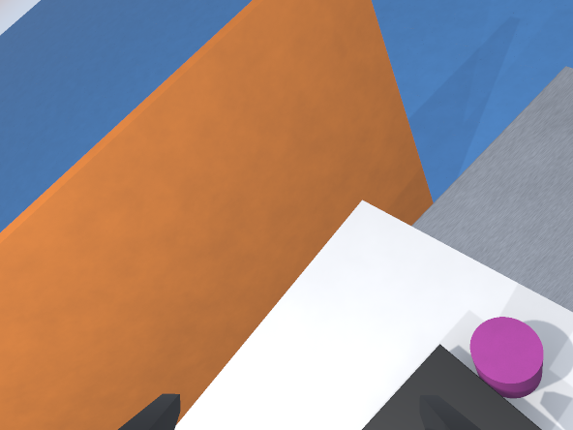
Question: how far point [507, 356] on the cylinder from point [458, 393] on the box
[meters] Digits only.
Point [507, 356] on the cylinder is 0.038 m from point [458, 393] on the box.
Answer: 0.038

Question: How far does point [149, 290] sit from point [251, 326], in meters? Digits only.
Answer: 0.221

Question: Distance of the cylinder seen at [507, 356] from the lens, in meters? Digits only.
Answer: 0.26

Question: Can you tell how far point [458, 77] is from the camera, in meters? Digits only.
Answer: 1.133

